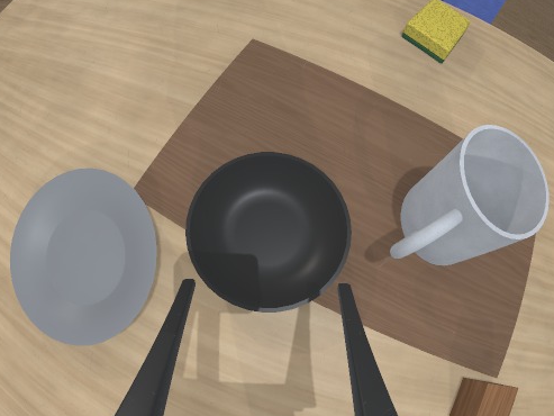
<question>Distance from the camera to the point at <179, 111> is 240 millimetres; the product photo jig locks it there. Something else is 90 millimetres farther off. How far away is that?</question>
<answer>330 millimetres.</answer>
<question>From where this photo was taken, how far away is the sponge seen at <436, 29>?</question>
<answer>257 millimetres.</answer>
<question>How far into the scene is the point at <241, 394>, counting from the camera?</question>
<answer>181 millimetres.</answer>
